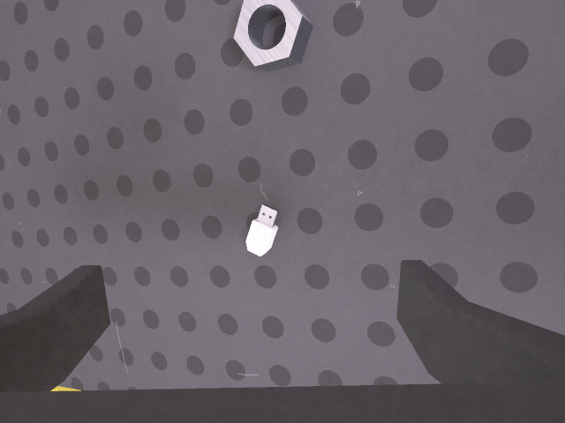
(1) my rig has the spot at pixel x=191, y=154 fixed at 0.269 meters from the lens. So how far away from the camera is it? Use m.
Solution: 0.269
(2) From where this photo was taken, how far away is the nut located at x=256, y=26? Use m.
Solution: 0.222
